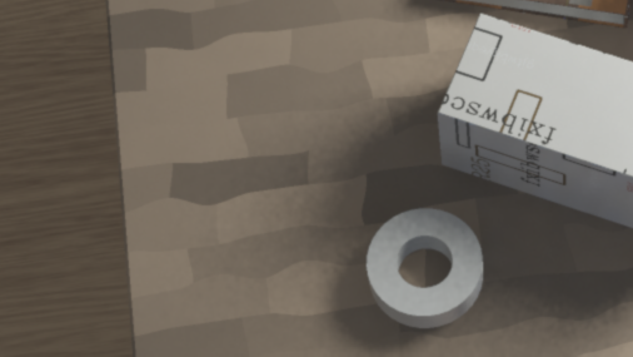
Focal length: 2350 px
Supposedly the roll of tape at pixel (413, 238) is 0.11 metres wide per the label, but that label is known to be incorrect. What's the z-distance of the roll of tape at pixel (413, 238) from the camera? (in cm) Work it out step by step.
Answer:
Physical span ≈ 6.5 cm
Endpoints: (367, 268), (482, 268)
Apparent span = 482 − 367 = 115 px
Distance = focal length × physical span ÷ apparent span = 2350 × 6.5 ÷ 115 = 132.8 cm
